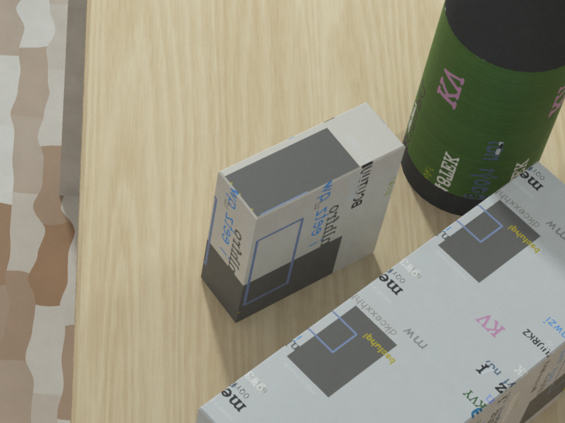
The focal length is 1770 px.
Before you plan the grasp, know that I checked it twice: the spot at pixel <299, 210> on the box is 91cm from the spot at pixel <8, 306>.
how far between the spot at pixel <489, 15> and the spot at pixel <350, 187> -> It comes to 9.7cm.
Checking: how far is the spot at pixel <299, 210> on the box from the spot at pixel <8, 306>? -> Based on your figure, 91cm.
